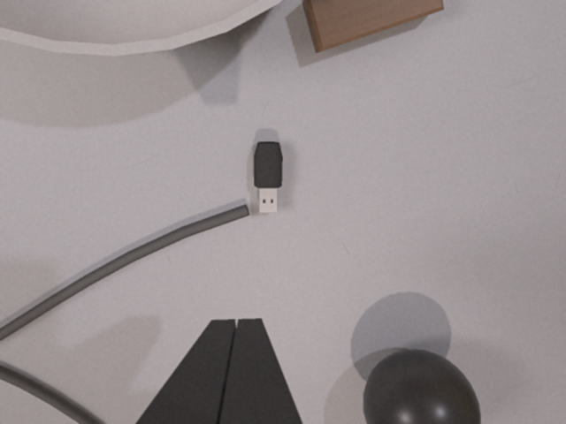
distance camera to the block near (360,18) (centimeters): 15.4
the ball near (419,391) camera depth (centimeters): 18.2
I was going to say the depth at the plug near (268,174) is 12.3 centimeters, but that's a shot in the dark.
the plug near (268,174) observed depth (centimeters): 17.7
